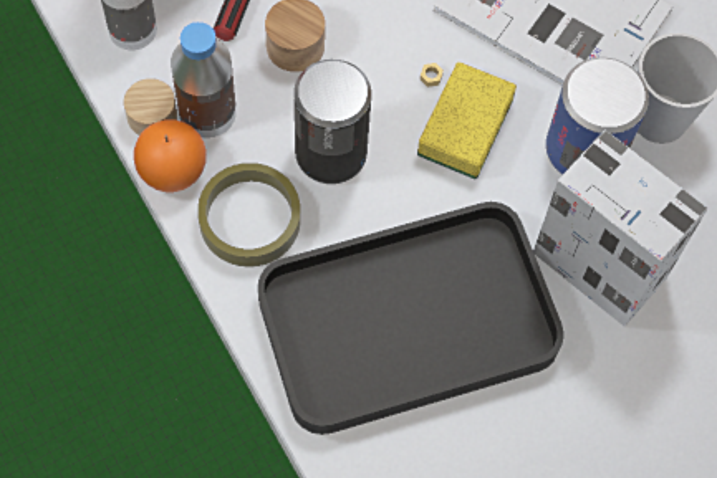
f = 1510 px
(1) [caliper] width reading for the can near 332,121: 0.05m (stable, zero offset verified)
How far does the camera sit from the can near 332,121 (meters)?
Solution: 1.02
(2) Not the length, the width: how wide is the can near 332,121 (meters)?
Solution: 0.05
